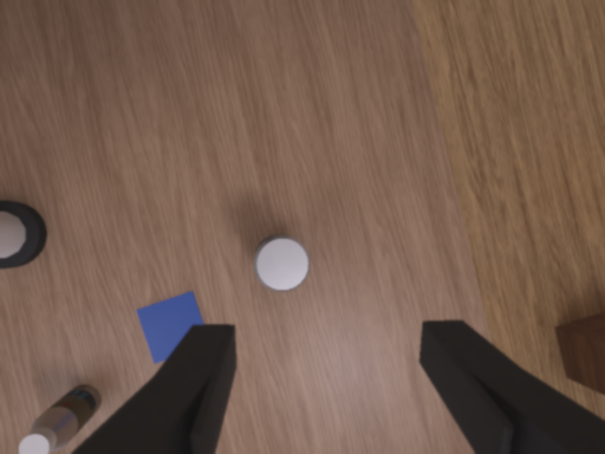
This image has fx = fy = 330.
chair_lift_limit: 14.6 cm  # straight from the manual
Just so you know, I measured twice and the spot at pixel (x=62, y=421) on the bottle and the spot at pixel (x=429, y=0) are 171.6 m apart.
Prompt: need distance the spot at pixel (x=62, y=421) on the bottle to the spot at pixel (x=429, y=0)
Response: Roughly 171.6 cm. The 171.6 m figure must have the wrong number or unit.

